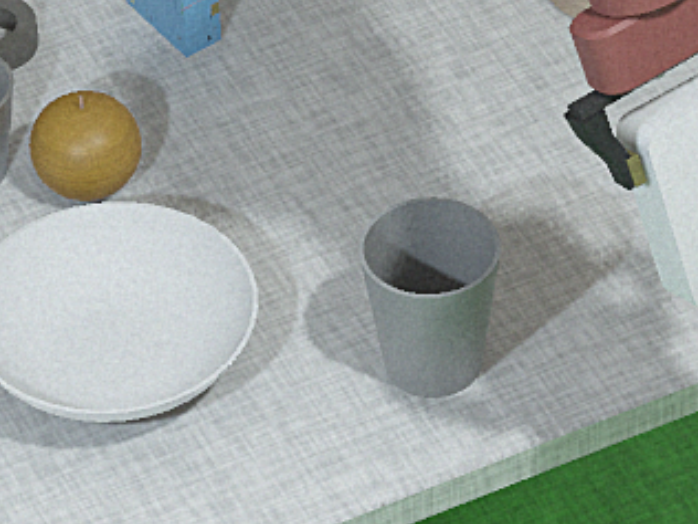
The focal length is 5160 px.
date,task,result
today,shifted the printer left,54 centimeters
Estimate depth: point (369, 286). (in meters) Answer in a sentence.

The camera depth at point (369, 286) is 3.19m.

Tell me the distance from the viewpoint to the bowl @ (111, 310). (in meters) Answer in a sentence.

Seen from the camera, the bowl @ (111, 310) lies at a depth of 3.3m.

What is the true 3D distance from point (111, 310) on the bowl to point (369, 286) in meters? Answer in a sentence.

Going straight from point (111, 310) on the bowl to point (369, 286) covers 0.2m.

